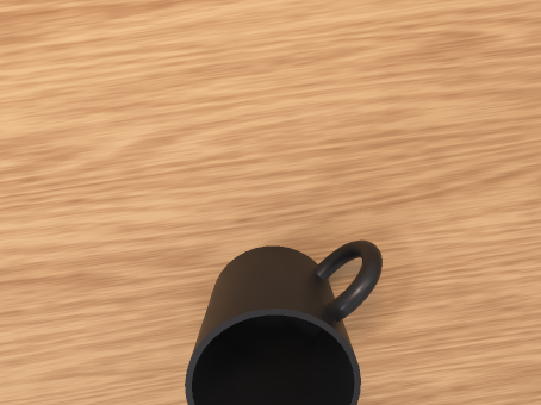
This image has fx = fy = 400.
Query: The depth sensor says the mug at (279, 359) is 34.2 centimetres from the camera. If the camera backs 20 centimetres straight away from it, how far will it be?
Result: 54.2 centimetres
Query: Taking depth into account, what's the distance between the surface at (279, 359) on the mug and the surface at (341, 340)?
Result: 13.3 centimetres
